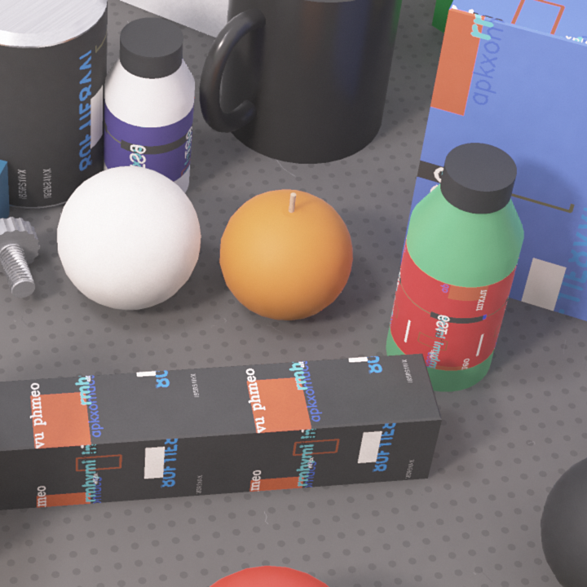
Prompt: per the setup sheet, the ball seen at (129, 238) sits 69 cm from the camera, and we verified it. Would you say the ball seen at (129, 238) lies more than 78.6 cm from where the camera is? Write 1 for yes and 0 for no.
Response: 0

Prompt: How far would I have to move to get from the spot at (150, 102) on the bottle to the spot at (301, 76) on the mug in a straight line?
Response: ~7.5 cm

